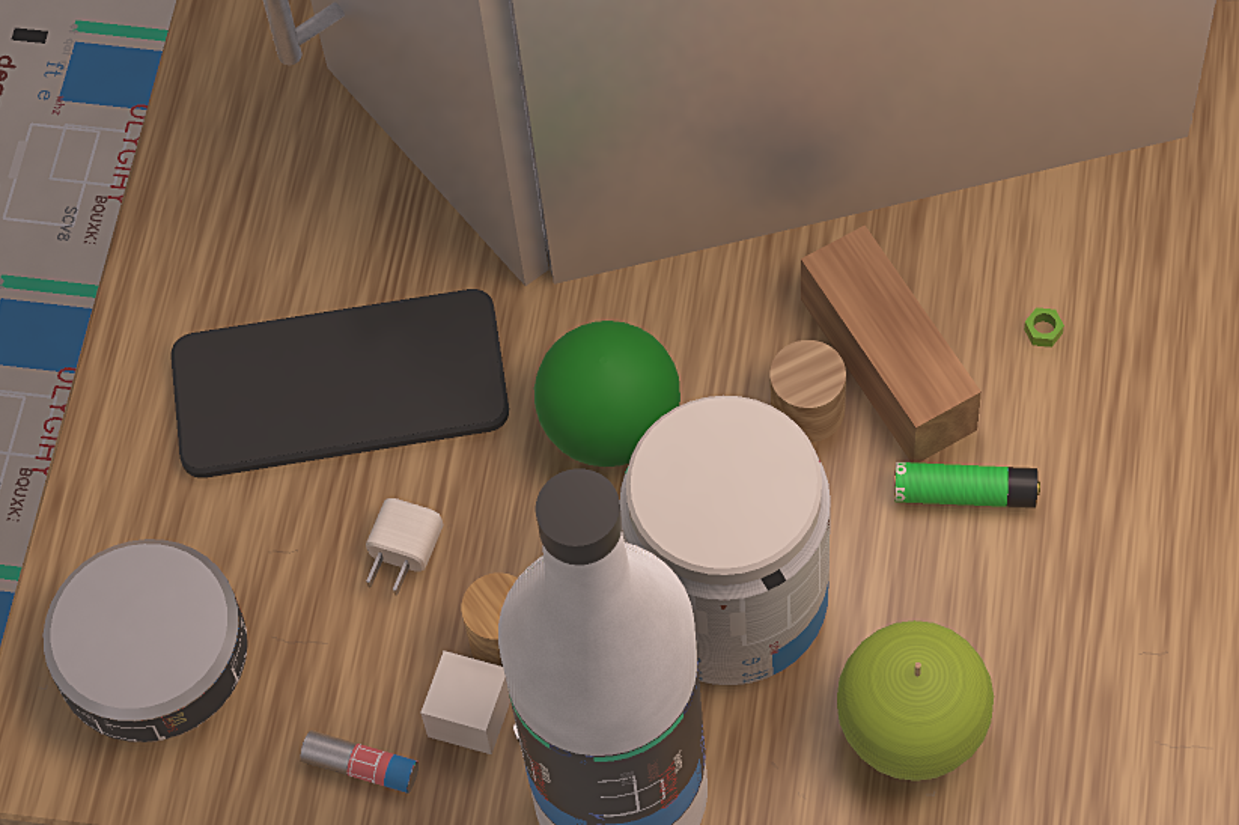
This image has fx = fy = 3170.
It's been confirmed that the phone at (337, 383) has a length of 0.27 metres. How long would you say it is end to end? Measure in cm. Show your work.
Real size ≈ 27.0 cm, as given
No estimate is needed, so the answer is 27.0 cm.
